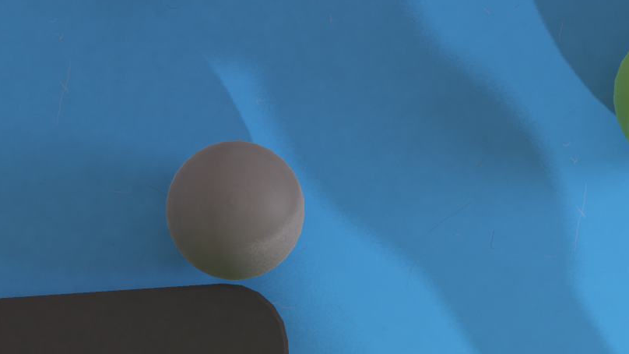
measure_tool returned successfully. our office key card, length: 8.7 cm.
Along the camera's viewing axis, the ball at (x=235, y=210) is 73.2 cm out.
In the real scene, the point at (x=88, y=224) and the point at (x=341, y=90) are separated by 12.2 cm, point to point.
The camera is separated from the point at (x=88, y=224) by 78.7 cm.
